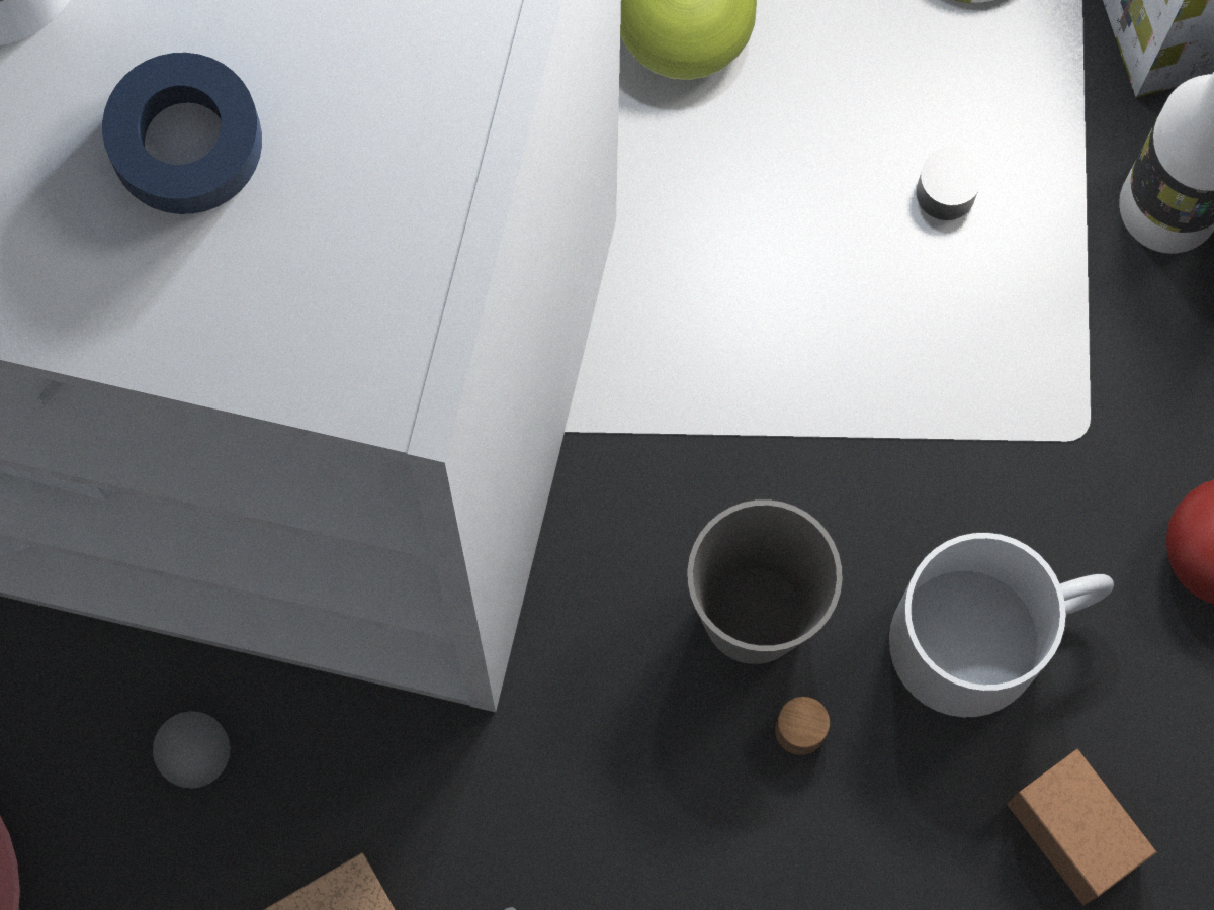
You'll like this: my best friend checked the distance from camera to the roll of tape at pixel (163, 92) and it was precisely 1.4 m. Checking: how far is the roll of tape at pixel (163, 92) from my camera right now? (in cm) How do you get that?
Distance = 140.0 cm (given)
Answer: 140.0 cm
